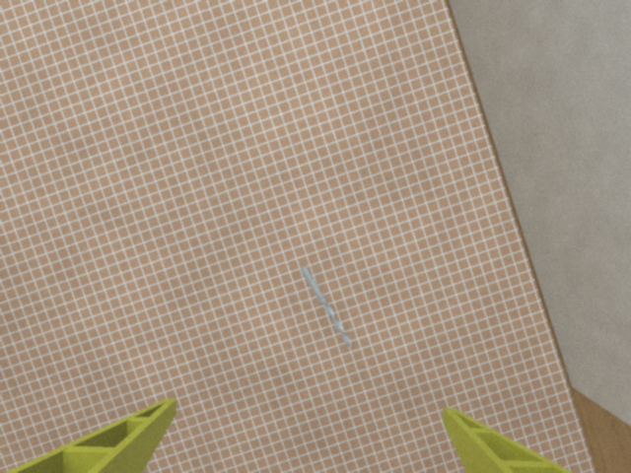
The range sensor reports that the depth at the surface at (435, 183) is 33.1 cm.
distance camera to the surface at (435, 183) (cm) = 33.1
